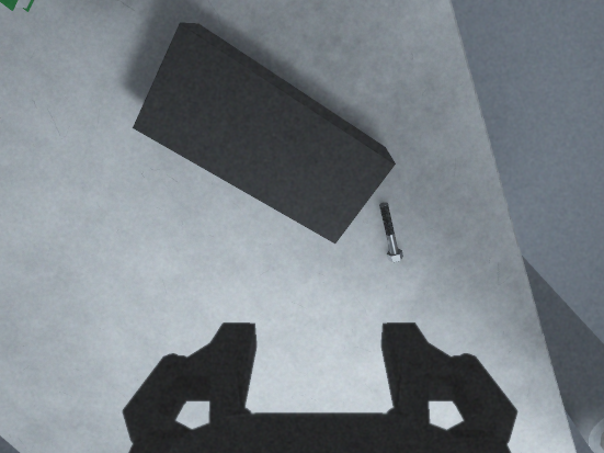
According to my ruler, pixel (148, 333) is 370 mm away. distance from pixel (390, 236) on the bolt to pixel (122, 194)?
It comes to 207 mm.
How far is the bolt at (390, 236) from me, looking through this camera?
The camera is 311 mm from the bolt at (390, 236).
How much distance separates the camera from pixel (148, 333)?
It's 370 mm.
